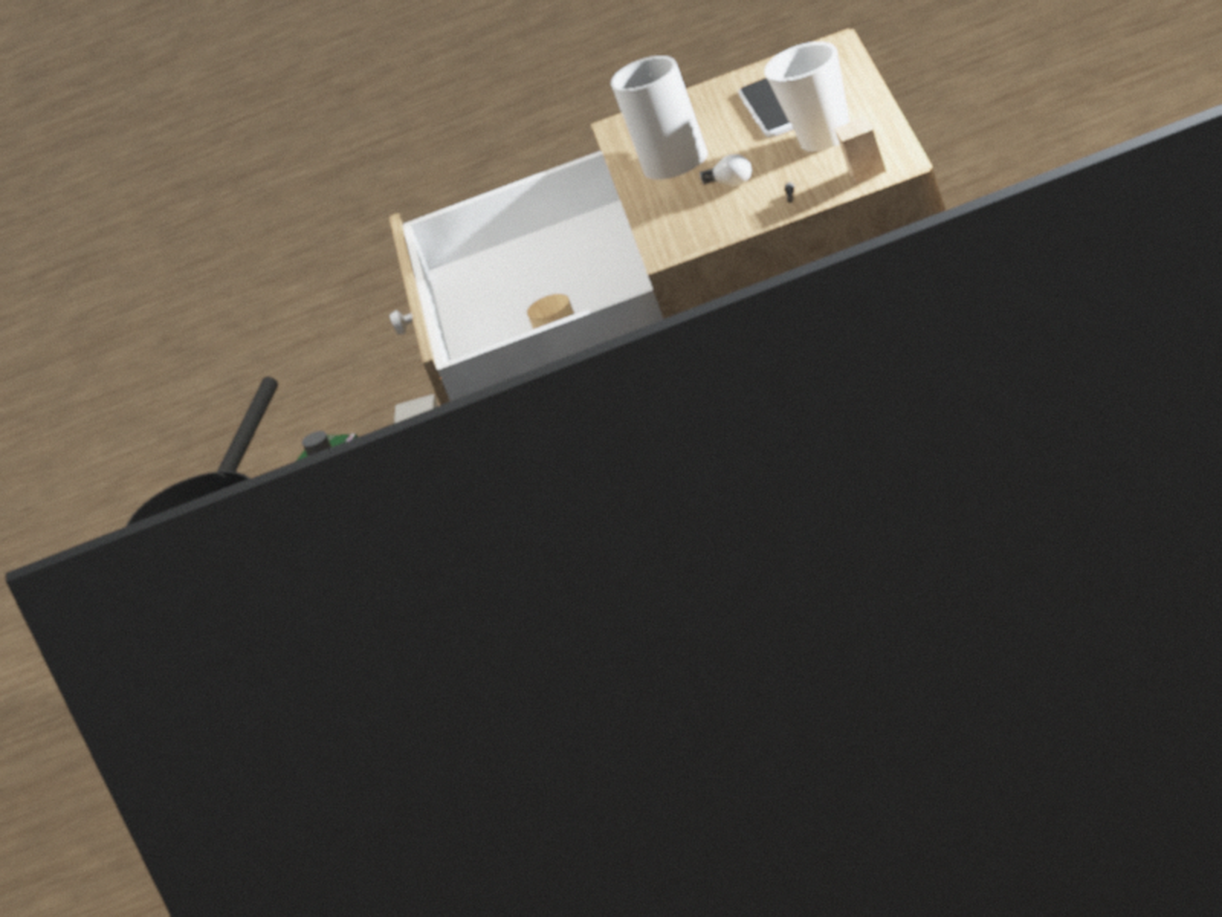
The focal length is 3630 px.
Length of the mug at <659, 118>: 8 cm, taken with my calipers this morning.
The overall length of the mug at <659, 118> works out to 8 cm.
